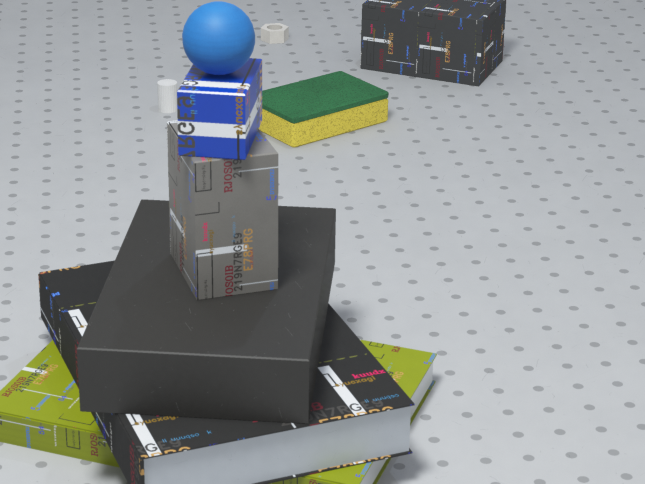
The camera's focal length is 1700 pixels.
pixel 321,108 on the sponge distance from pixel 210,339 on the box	0.562 m.
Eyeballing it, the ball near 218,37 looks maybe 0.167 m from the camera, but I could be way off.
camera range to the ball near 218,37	0.975 m.
